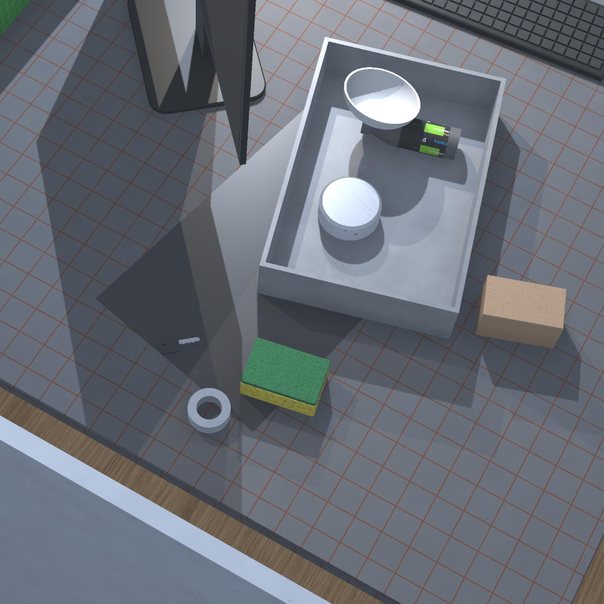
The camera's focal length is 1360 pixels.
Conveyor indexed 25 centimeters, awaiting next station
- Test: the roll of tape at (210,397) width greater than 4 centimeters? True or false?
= True.
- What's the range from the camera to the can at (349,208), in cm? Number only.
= 183
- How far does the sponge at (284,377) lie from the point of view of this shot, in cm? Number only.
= 170
